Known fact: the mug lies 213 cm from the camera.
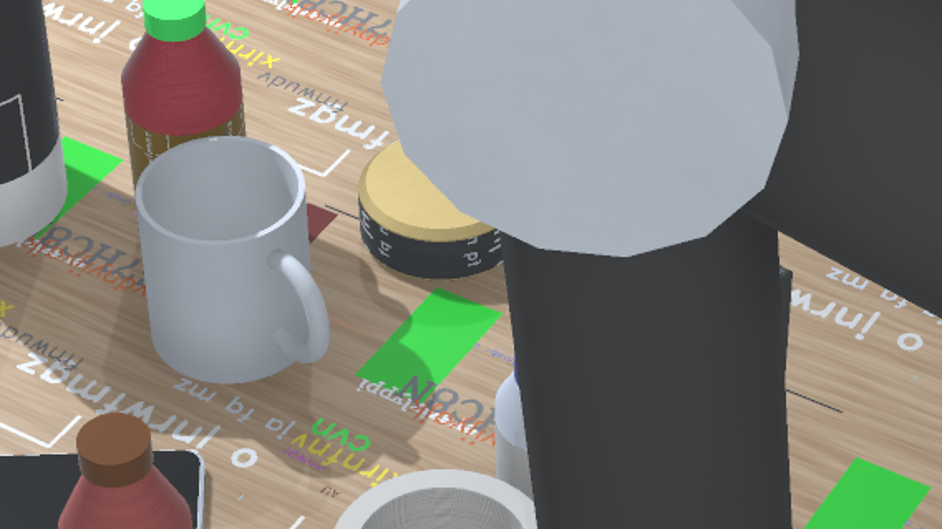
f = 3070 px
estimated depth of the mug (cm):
213
